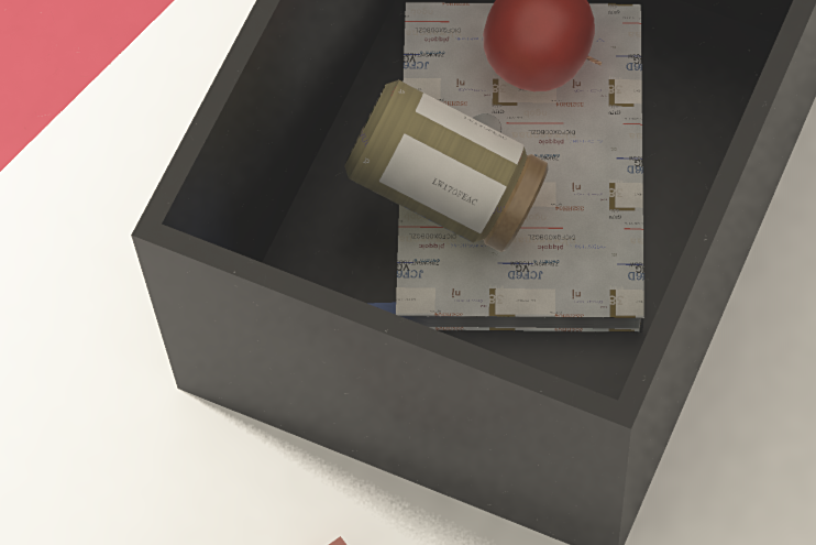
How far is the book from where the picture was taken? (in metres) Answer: around 1.67m
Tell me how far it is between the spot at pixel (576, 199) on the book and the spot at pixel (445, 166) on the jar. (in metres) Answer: around 0.11m
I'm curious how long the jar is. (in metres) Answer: around 0.11m
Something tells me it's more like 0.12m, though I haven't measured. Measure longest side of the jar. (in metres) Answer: around 0.11m
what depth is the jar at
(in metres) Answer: around 1.59m
